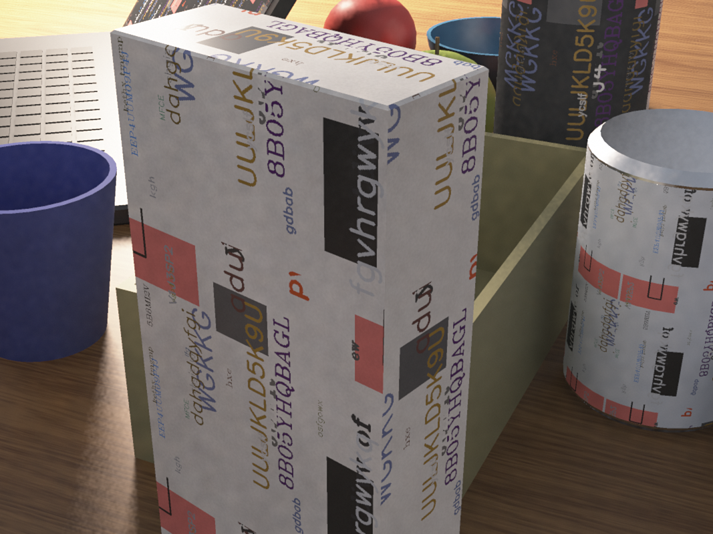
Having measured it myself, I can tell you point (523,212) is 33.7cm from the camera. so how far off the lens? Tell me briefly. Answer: 33.7cm, going by the figure you gave.
